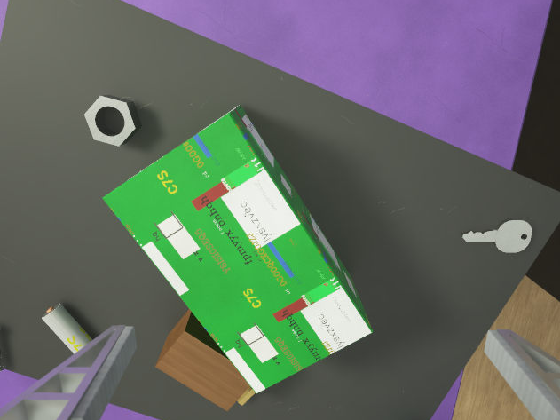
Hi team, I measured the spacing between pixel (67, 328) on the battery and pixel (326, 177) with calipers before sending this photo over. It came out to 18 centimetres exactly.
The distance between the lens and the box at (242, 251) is 18.5 centimetres.
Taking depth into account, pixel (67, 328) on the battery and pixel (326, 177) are 18 centimetres apart.
